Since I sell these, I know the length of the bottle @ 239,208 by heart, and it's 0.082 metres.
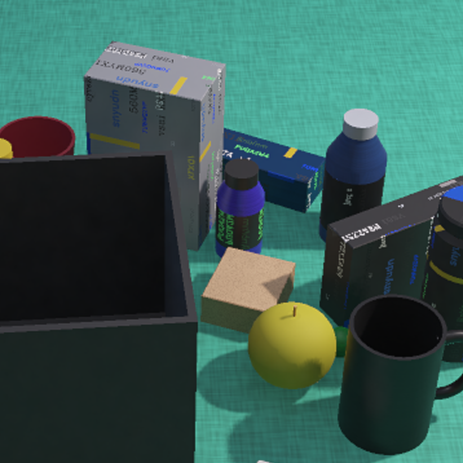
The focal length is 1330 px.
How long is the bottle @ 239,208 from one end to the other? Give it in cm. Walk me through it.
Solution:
Real span = 8.2 cm (from the question)
Answer: 8.2 cm
